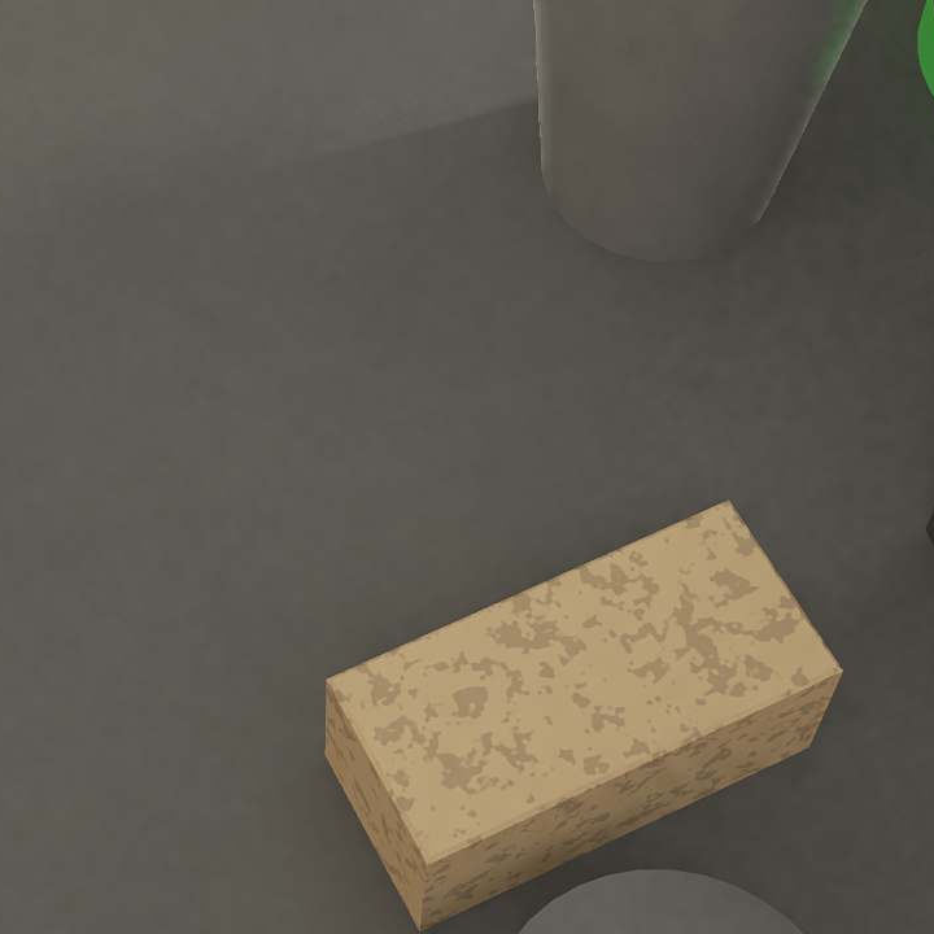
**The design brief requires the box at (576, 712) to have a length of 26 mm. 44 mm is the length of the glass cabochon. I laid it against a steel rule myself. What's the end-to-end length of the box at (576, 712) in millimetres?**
roughly 80 mm

